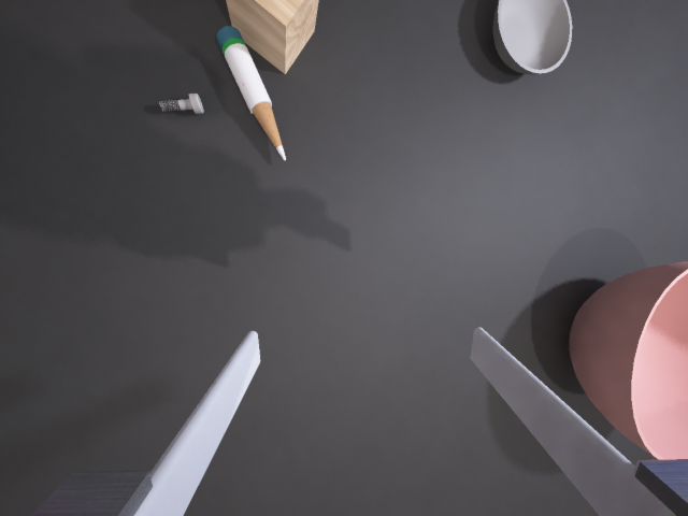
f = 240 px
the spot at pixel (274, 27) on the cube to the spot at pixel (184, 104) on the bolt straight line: 2.9 inches
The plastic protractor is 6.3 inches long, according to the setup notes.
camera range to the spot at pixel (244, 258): 7.1 inches
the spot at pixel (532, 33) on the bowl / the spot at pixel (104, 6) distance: 13.4 inches
